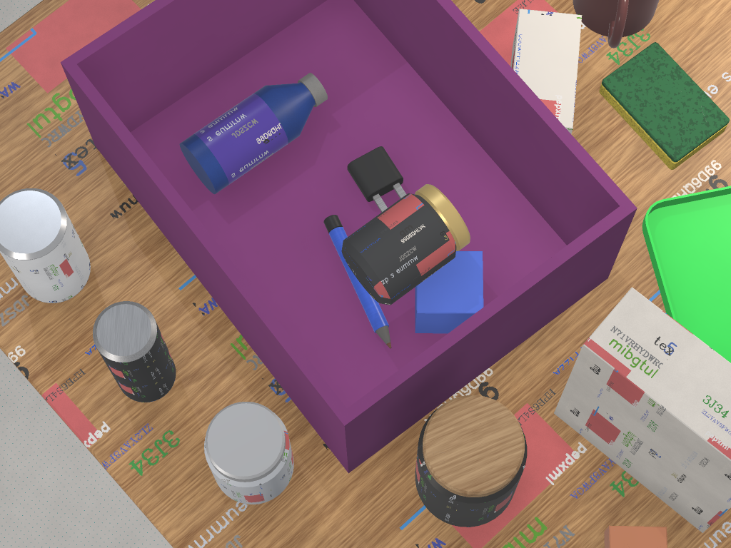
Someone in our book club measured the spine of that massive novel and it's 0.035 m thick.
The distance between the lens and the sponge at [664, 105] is 1.44 m.
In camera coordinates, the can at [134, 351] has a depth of 1.25 m.
